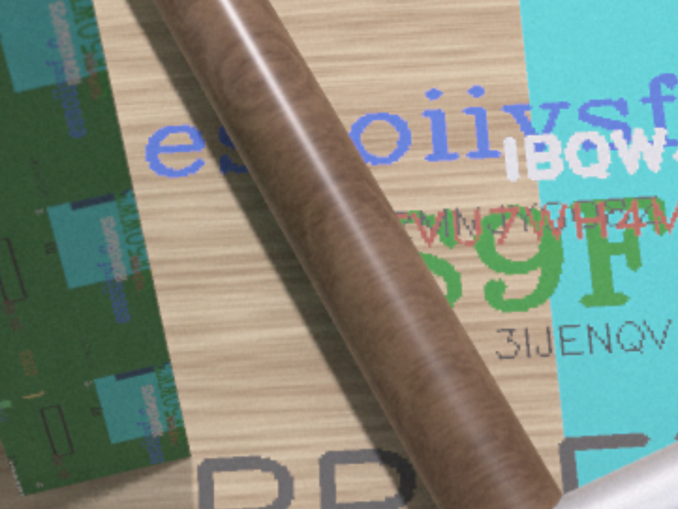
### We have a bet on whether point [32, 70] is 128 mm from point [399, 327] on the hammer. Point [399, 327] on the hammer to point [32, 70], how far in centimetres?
14.2 cm

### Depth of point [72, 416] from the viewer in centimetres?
52.1 cm

